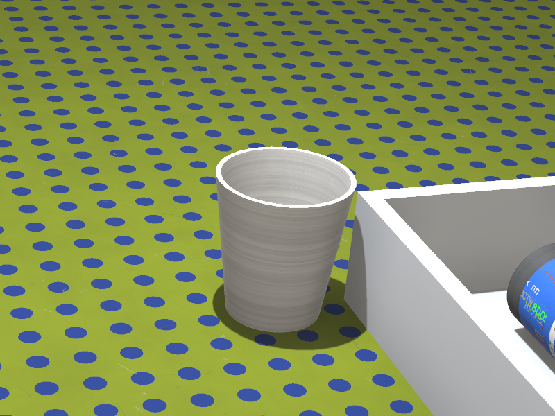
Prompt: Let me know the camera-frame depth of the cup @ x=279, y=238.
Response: 0.831 m

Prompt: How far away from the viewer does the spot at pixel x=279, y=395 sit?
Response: 0.809 m

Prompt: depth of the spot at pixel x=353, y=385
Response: 0.825 m

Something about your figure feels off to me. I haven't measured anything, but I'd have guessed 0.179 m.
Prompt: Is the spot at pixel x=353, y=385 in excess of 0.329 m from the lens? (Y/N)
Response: Y

